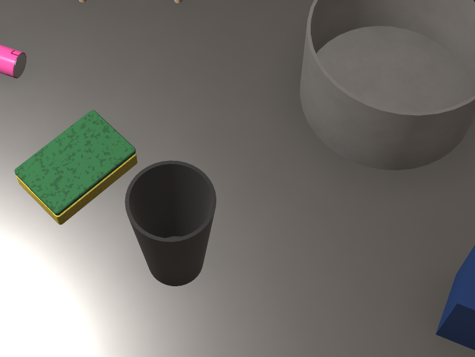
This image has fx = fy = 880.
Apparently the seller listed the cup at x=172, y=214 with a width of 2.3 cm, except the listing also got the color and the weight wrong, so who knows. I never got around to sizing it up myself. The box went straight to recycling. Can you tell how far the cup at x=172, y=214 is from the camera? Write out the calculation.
True span ≈ 6.6 cm
Opposite edges: (127, 213), (210, 231)
Span in pixels = √((210 − 127)² + (231 − 213)²) = 85 px
Distance = focal length × true span ÷ span in pixels = 880 × 6.6 ÷ 85 = 68.3 cm
